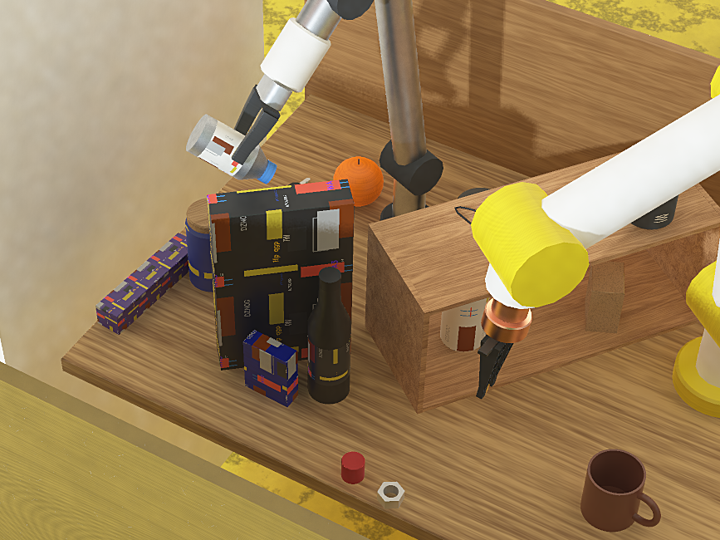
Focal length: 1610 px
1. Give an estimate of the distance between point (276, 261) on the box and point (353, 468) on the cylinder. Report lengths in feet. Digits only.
1
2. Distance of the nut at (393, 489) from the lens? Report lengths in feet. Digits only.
7.1
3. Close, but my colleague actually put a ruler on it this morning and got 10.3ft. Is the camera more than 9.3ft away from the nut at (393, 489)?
Yes
